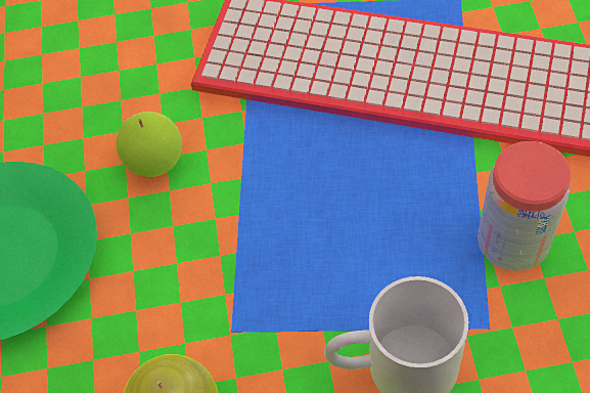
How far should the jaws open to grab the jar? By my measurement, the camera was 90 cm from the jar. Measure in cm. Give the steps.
Distance from the camera = 90.0 cm (given)
Opposite edges: (485, 193), (559, 217)
Apparent size = √((559 - 485)² + (217 - 193)²) = 78 px
Focal length ≈ 870 px
True size = distance from the camera × apparent size / focal length = 90.0 × 78 / 870 = 8.1 cm
